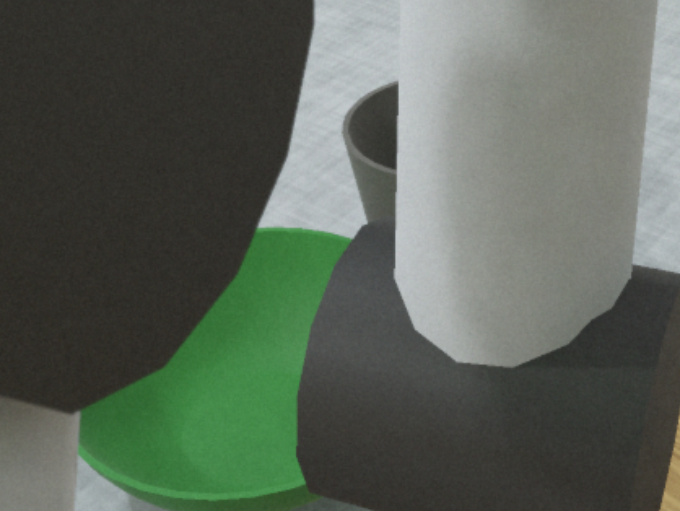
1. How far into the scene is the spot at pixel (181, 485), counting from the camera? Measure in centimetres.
I'd say 53.8 centimetres.
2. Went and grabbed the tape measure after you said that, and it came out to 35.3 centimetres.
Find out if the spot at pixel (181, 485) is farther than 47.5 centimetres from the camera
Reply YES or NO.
NO.
